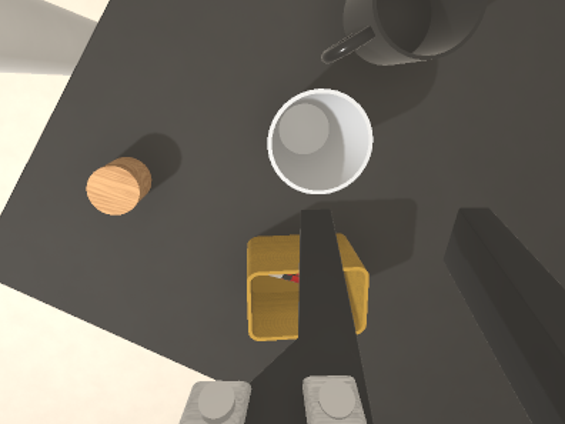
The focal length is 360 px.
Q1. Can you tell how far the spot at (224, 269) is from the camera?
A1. about 14.9 in

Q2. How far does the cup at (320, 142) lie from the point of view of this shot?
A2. about 13.2 in

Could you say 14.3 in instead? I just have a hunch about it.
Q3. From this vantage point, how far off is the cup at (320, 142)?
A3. about 13.2 in

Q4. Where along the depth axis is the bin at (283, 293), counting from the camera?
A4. about 15.3 in

